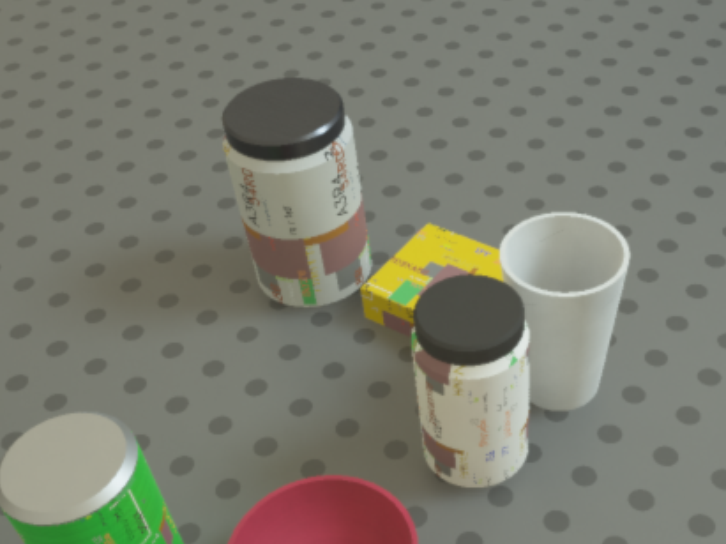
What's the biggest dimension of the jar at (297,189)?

It's 15.2cm long.

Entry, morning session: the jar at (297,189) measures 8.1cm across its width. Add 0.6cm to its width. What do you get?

That comes to 8.7cm.

